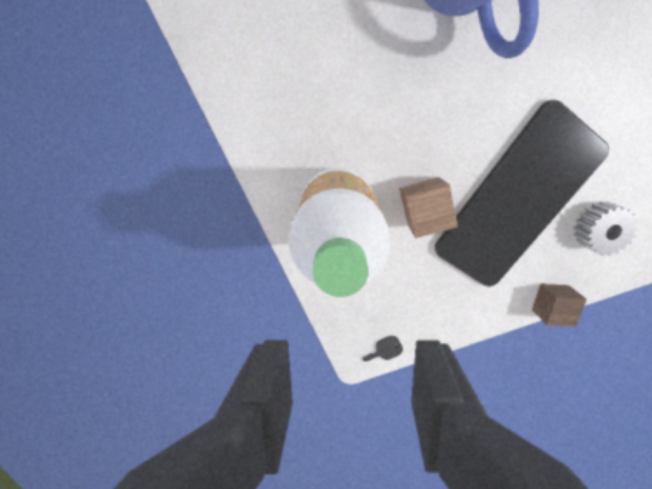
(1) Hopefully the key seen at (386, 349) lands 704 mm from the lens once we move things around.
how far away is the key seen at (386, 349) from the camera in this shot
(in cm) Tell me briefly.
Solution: 38.1 cm from the camera.
